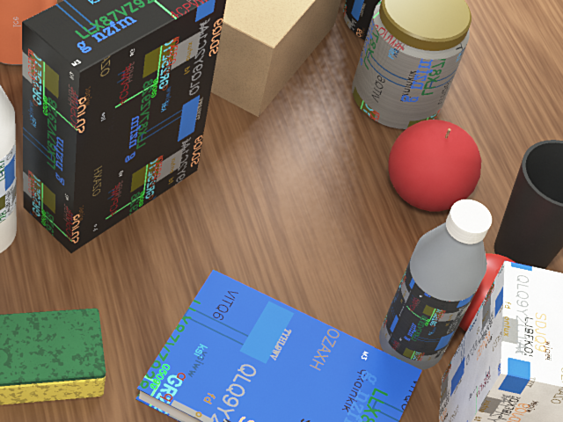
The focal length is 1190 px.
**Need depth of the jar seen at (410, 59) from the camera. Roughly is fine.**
Maybe 104 cm.

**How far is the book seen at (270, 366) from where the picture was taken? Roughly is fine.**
That's 92 cm.

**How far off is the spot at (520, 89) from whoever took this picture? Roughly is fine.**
I'd say 118 cm.

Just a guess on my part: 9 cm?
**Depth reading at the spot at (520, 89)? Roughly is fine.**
118 cm.

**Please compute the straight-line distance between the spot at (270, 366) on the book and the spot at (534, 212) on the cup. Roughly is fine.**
That's roughly 25 cm.

